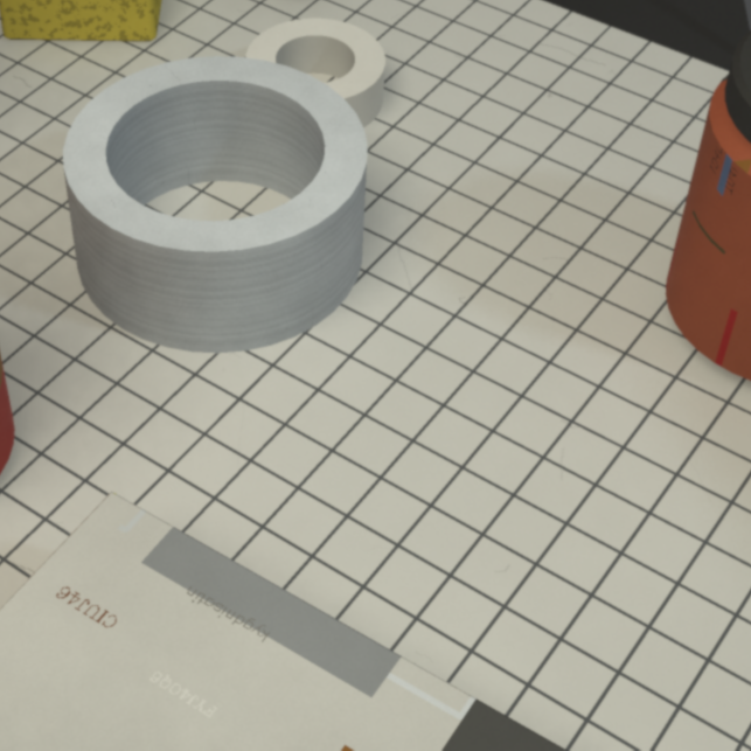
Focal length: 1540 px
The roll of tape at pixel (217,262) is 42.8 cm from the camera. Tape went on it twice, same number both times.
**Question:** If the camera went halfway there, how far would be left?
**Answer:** 21.4 cm.

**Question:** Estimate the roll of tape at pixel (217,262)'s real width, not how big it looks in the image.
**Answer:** ~8.5 cm.

